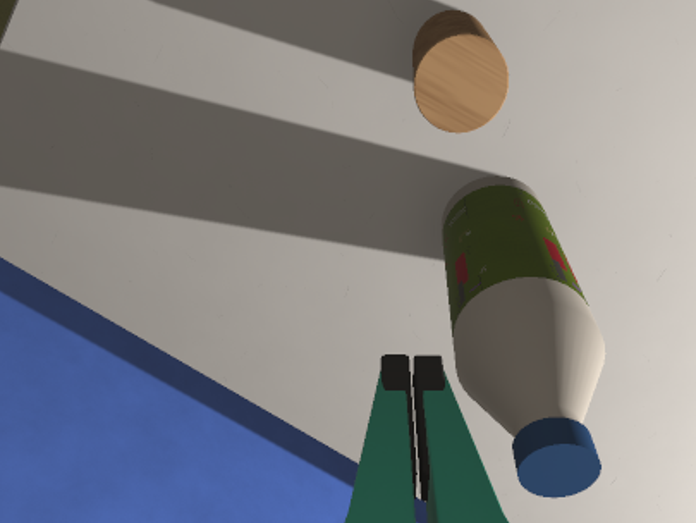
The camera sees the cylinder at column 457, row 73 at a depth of 25.2 cm.
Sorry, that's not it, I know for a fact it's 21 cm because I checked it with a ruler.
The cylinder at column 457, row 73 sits 21 cm from the camera.
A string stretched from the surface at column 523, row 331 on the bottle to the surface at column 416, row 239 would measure 13.5 cm.
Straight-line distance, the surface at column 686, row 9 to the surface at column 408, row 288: 19.1 cm.
